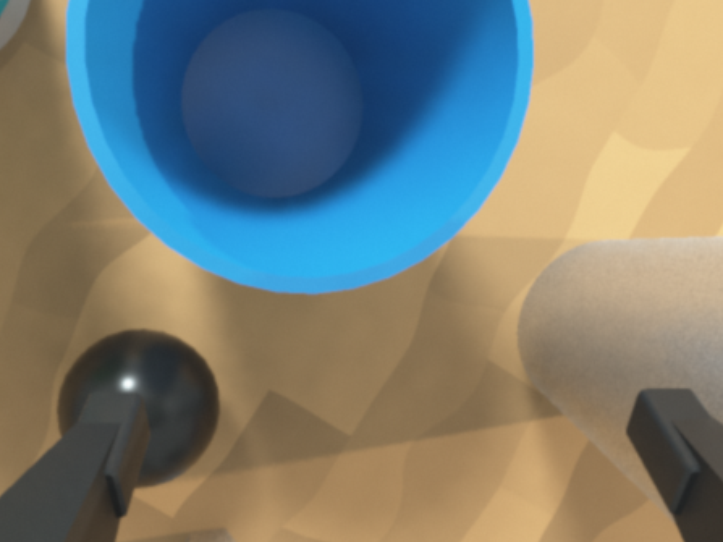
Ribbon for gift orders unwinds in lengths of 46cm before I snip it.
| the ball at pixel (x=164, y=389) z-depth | 15.9cm. |
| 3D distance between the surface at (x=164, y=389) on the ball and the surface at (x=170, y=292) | 4.2cm. |
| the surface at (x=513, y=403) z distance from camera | 22.3cm. |
